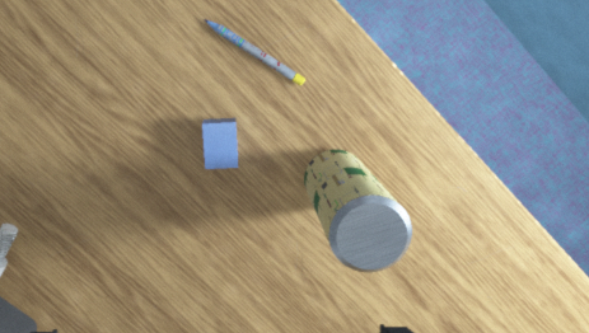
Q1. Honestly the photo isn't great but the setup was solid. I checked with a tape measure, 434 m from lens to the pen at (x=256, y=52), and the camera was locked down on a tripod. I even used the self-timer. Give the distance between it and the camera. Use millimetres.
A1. That 434 m doesn't fit this picture. I'd estimate 434 mm.

